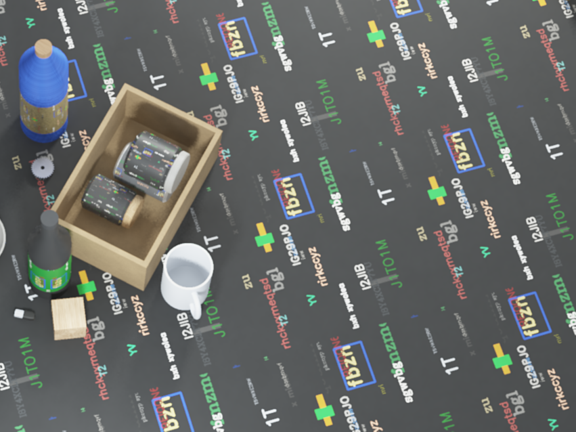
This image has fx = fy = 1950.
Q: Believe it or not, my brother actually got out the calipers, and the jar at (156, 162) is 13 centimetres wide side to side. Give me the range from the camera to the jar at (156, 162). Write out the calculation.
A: True size ≈ 13.0 cm (your figure)
Edges: (129, 149), (182, 175)
Size in the image = √((182 − 129)² + (175 − 149)²) = 59 px
Distance = focal length × true size ÷ size in the image = 1950 × 13.0 ÷ 59 = 429.7 cm
